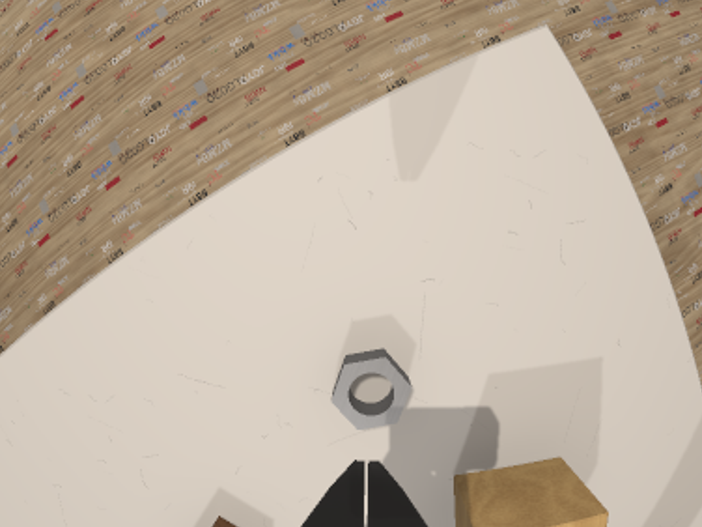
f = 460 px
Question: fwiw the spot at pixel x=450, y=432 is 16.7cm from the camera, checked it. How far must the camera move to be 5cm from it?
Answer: 11.7cm.

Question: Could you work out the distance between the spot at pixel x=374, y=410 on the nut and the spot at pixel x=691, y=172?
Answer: 79.5cm.

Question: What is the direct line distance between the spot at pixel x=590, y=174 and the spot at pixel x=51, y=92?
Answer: 84.7cm.

